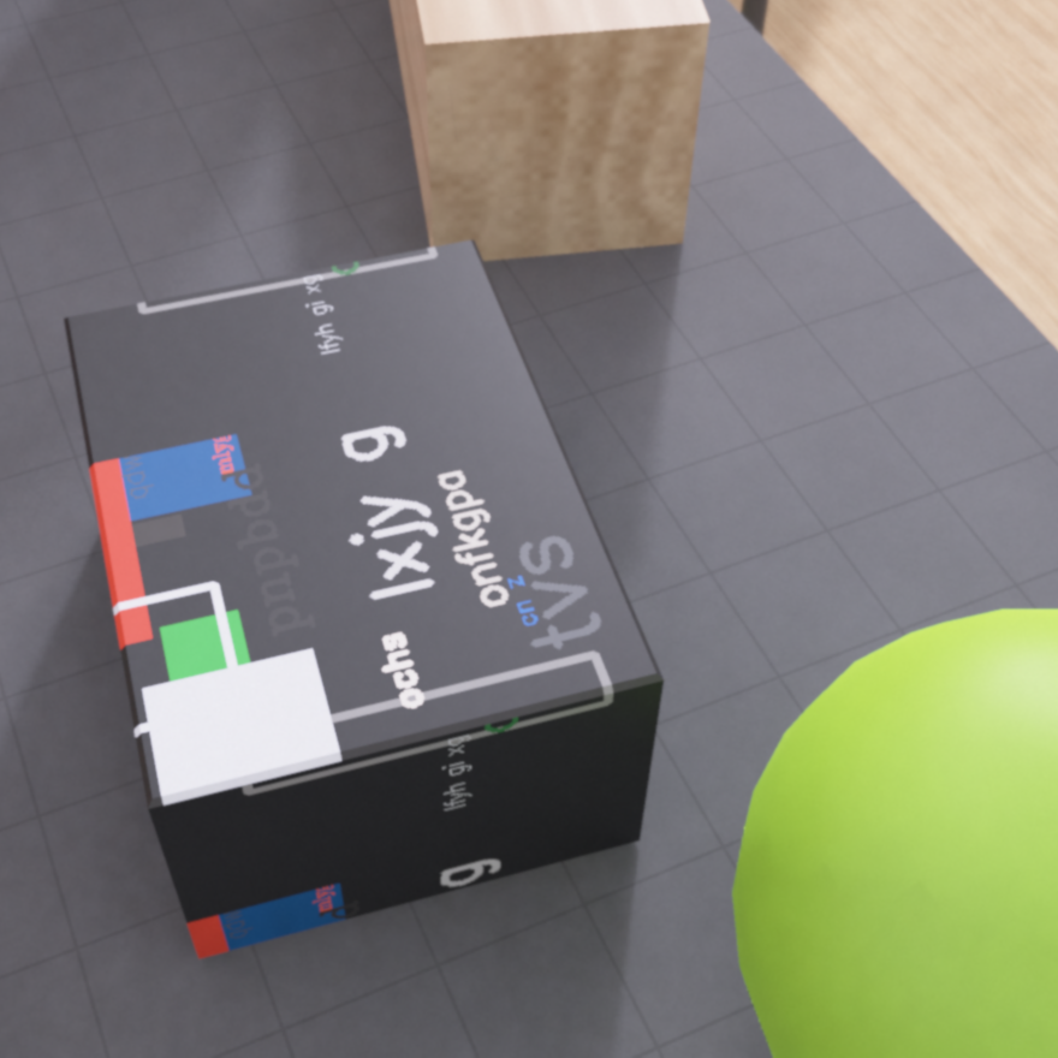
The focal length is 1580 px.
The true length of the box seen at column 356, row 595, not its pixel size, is 3.8 inches.
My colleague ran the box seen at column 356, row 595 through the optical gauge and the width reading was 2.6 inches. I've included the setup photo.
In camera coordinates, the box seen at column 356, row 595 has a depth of 8.3 inches.
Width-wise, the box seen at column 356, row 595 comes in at 2.6 inches.
